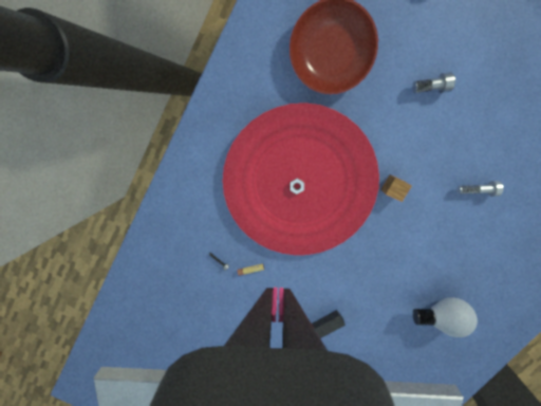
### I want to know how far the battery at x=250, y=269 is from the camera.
50.2cm

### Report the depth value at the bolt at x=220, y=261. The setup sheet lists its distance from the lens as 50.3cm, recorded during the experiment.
50.3cm

